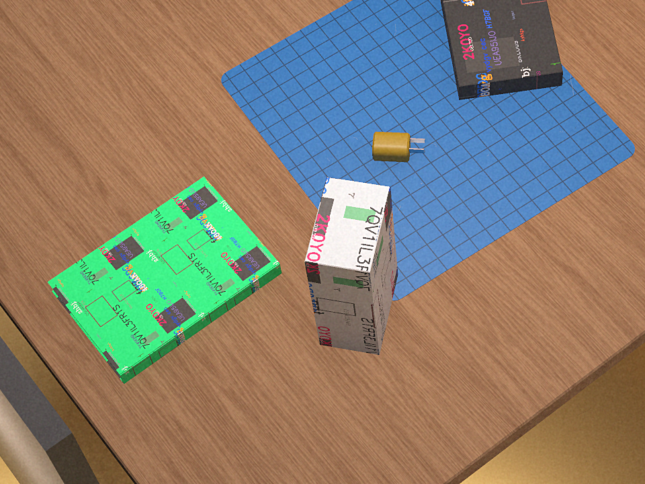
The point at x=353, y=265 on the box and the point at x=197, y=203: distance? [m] ~0.29 metres.
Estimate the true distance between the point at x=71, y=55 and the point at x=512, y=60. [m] ~0.5 metres.
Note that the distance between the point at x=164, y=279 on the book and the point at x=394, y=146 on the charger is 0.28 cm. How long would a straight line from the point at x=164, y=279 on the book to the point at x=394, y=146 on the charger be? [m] Roughly 0.28 metres. The 0.28 cm figure must have the wrong number or unit.
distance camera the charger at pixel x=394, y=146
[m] ~1.81 metres.
